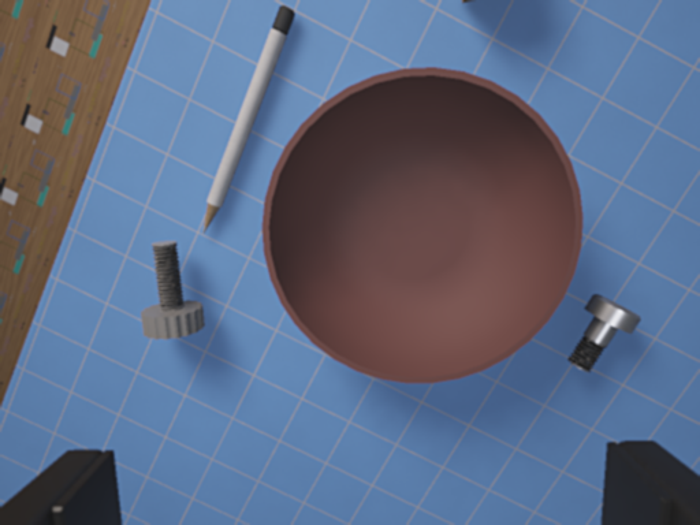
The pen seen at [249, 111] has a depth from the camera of 22.1 cm.
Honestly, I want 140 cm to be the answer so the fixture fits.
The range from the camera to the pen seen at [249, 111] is 22.1 cm.
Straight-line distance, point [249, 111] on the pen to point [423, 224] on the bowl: 9.7 cm.
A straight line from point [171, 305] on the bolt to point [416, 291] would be 11.9 cm long.
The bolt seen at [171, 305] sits 23.1 cm from the camera.
